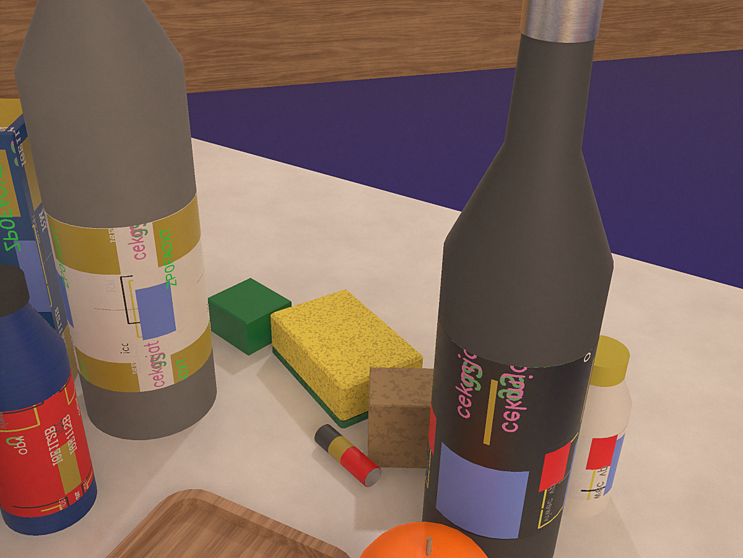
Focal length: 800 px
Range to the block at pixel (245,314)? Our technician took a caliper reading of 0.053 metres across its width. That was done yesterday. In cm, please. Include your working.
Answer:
Physical span = 5.3 cm (as stated)
Edges: (213, 295), (270, 329)
Span in the image = sqrt((270 - 213)^2 + (329 - 295)^2) = 66 px
Distance from the camera = focal length * physical span / span in the image = 800 * 5.3 / 66 = 64.2 cm
